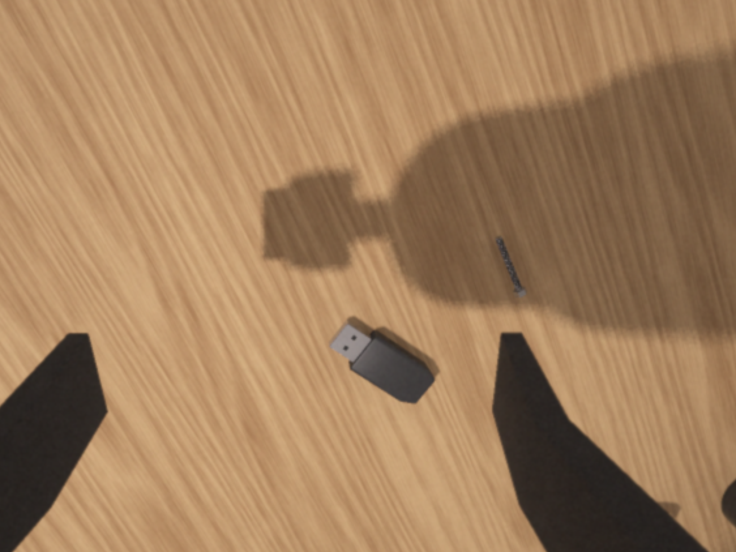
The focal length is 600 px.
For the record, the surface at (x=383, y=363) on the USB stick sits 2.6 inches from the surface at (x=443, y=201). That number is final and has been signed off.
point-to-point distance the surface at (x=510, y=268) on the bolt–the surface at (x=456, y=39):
3.4 inches
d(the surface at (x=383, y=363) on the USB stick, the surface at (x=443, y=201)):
2.6 inches
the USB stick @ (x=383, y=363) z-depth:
9.1 inches
